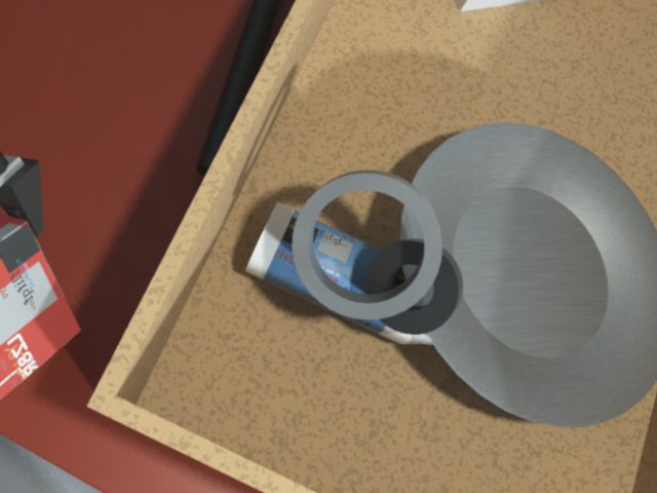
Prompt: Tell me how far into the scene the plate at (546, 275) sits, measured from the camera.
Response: 62.3cm

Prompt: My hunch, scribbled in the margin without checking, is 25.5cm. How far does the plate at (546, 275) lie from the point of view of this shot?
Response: 62.3cm

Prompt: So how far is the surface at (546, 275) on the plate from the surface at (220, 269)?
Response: 26cm

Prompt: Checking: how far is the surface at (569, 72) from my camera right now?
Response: 72.2cm

